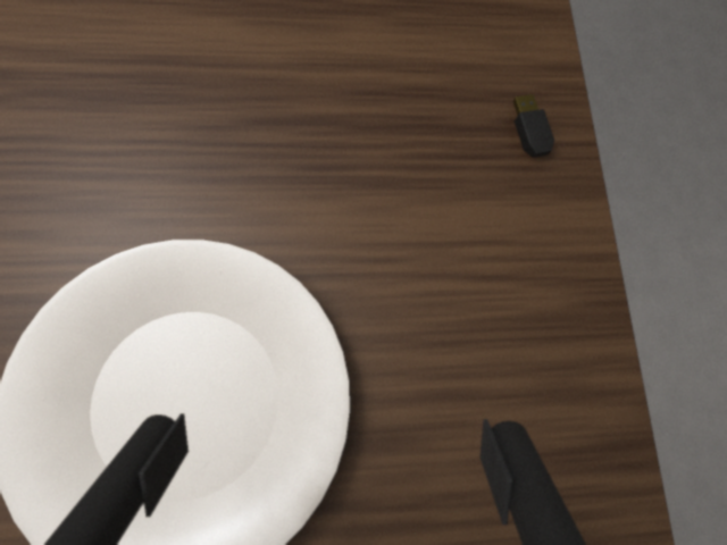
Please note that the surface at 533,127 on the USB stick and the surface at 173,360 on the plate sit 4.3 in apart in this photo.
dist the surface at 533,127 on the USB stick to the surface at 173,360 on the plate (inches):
4.3
